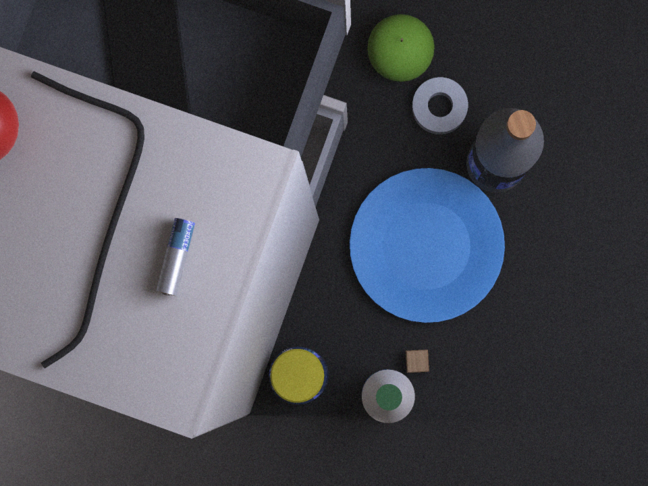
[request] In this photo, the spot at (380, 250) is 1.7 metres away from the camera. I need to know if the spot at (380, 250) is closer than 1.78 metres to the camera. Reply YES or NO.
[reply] YES
